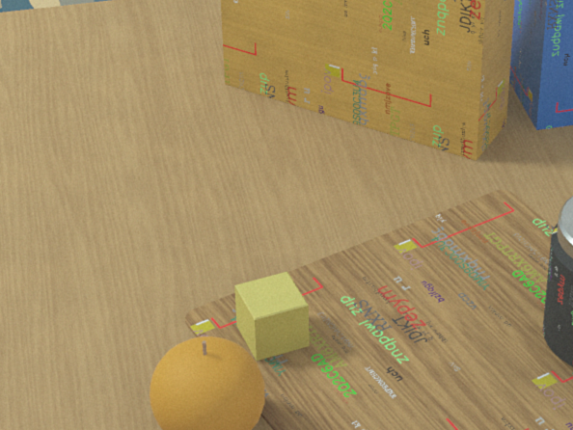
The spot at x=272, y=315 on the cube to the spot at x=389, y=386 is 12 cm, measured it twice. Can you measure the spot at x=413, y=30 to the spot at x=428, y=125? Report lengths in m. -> 0.112
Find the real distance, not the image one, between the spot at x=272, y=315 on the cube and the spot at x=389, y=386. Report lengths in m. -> 0.12
